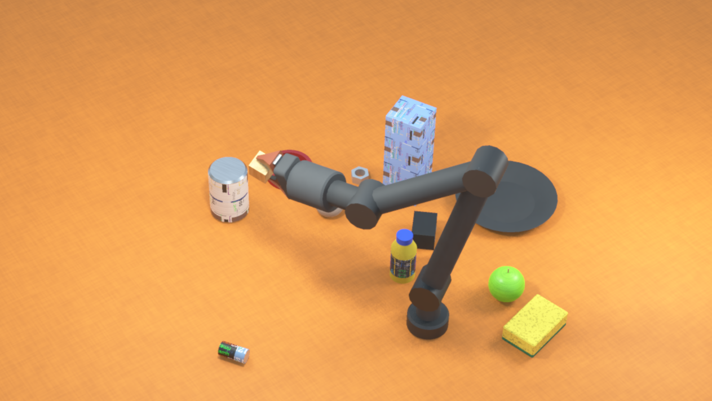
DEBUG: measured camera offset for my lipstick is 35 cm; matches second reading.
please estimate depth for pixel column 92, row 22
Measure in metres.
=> About 3.39 m
